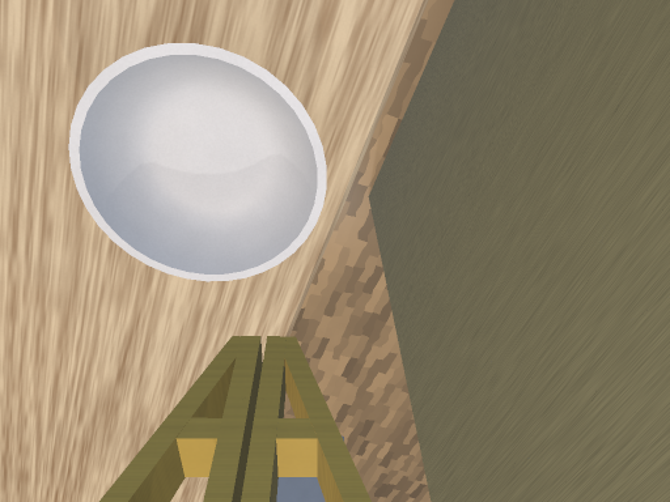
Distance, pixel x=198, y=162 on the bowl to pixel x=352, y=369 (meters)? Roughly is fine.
1.4 m
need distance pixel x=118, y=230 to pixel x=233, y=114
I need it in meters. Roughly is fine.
0.05 m
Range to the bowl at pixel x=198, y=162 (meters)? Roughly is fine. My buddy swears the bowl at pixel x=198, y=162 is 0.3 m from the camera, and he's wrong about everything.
0.17 m
